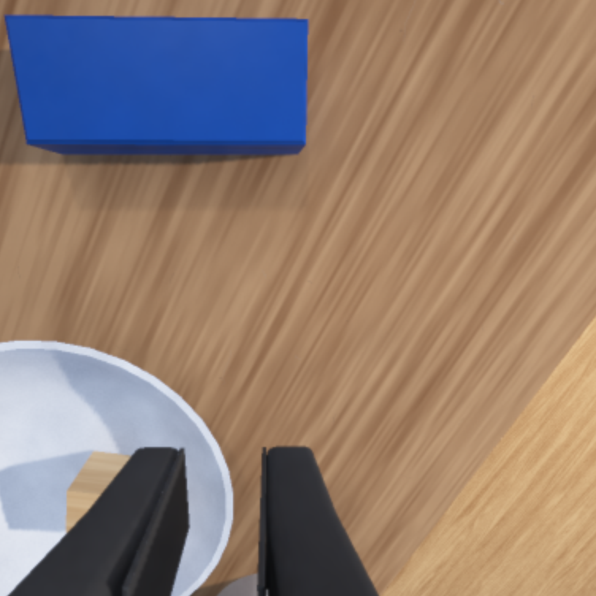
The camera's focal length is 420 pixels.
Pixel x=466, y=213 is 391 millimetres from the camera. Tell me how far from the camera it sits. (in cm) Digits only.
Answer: 39.1
